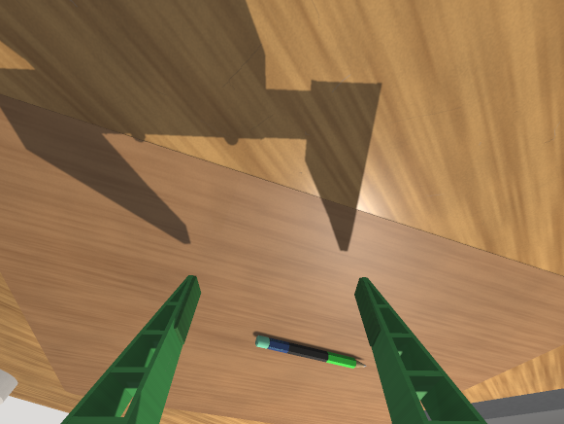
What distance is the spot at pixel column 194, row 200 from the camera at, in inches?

5 inches

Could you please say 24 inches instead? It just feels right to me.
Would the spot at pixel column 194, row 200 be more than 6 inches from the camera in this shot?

no

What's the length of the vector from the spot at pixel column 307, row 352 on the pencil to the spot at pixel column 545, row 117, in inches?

8 inches

